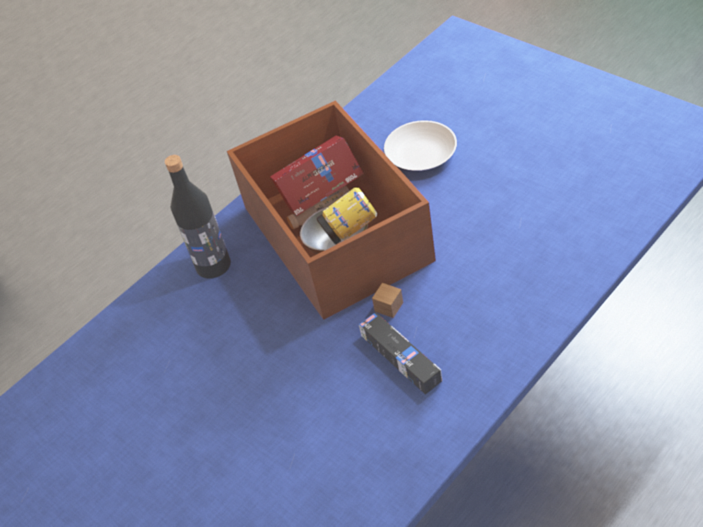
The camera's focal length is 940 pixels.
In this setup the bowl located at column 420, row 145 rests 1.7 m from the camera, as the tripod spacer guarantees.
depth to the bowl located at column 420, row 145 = 1.7 m.
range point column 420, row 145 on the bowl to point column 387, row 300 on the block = 0.38 m.
